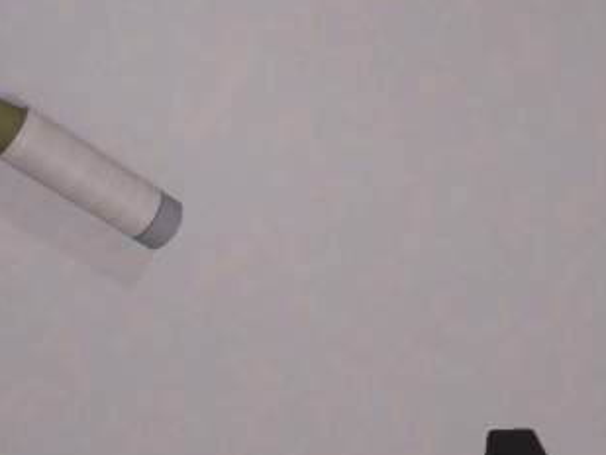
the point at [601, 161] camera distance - 33.7 centimeters
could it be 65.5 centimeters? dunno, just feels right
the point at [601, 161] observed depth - 33.7 centimeters
